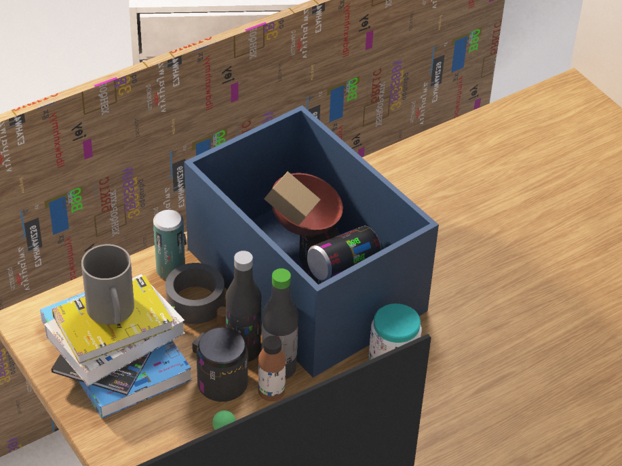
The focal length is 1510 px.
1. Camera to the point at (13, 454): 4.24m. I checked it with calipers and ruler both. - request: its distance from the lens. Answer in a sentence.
It's 4.24m.
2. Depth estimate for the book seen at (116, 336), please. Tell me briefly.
3.15m.
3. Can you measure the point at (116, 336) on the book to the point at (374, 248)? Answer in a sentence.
It comes to 0.6m.
